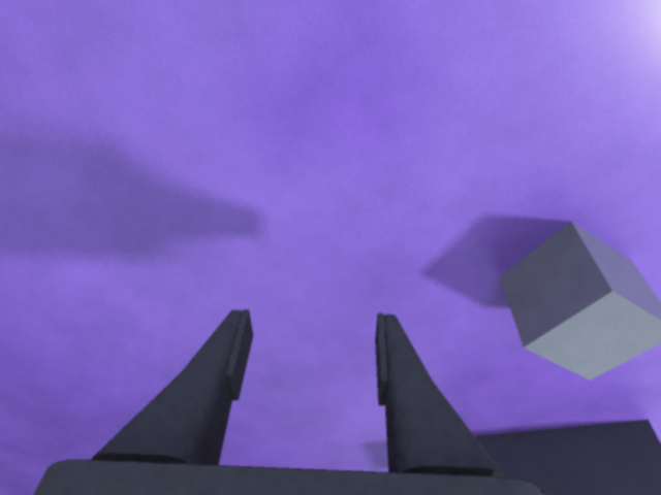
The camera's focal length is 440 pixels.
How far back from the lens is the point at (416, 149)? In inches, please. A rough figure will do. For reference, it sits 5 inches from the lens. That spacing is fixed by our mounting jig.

5 inches.

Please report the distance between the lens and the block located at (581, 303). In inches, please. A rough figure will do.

About 5 inches.

